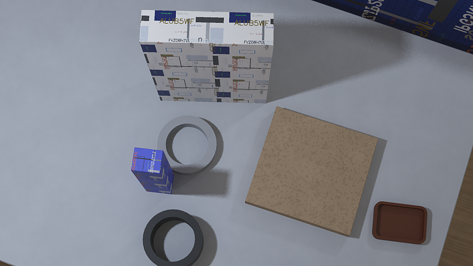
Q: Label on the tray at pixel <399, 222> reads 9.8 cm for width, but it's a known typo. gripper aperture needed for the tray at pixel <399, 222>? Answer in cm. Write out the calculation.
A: Distance from the camera ≈ 123.2 cm
Edge pixels: (373, 219), (426, 226)
Apparent size = √((426 − 373)² + (226 − 219)²) = 53 px
Focal length ≈ 700 px
Actual size = distance from the camera × apparent size ÷ focal length = 123.2 × 53 ÷ 700 = 9.3 cm
